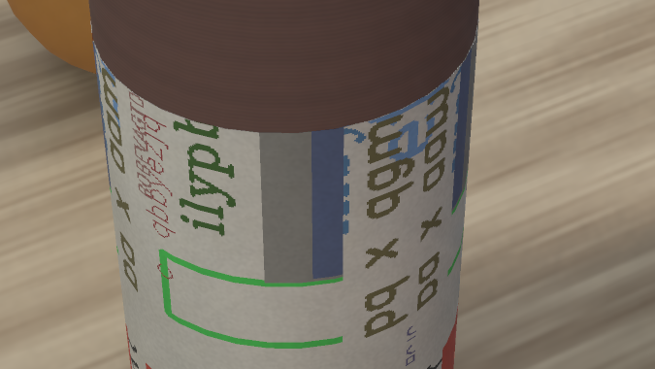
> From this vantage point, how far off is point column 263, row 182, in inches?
8.6 in.
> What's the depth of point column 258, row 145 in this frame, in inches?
8.4 in.
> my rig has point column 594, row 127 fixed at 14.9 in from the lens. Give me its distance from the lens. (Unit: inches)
14.9 in.
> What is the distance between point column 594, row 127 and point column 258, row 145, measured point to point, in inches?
7.1 in.
